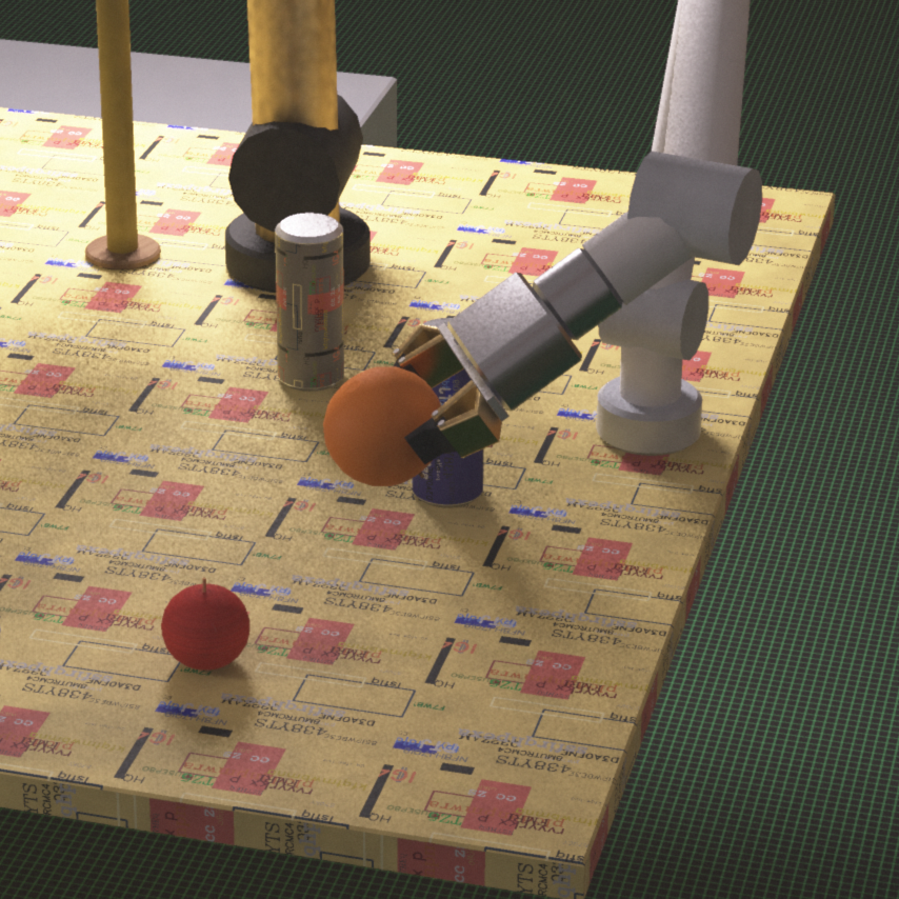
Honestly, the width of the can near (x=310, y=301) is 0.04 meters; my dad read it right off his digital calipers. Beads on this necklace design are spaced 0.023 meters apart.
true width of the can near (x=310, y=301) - 0.04 meters
